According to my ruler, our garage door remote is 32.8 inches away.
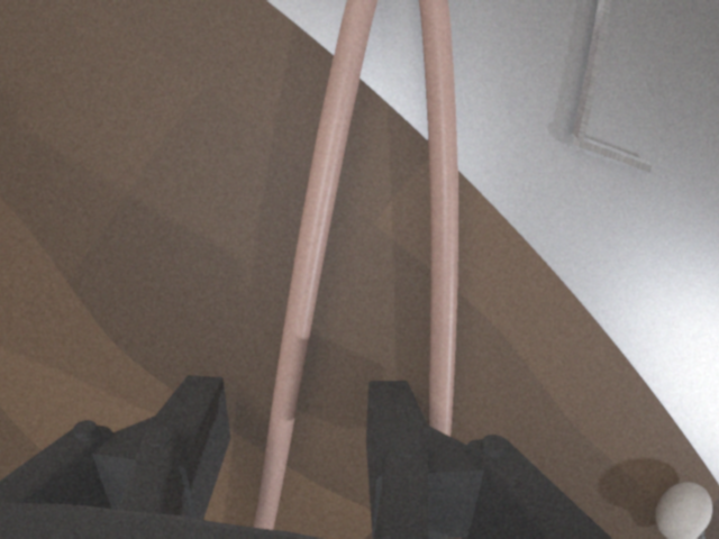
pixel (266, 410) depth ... 4.1 inches
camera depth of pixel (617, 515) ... 5 inches
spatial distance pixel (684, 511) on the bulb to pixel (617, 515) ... 0.9 inches
